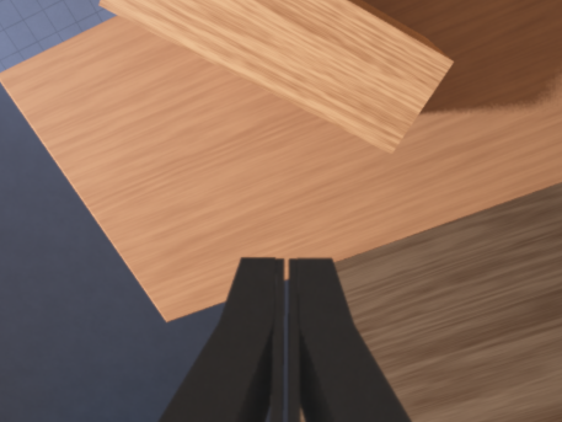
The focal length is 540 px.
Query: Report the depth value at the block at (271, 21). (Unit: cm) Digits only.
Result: 23.6
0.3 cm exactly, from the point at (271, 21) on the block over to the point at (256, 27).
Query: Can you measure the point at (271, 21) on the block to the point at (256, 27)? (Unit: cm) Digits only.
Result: 0.3
